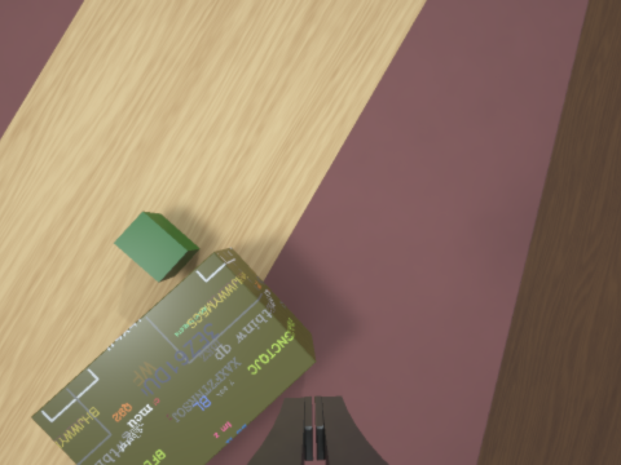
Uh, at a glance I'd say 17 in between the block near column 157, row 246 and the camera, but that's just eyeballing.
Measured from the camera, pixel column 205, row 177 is 13.9 in away.
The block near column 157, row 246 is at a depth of 12.2 in.
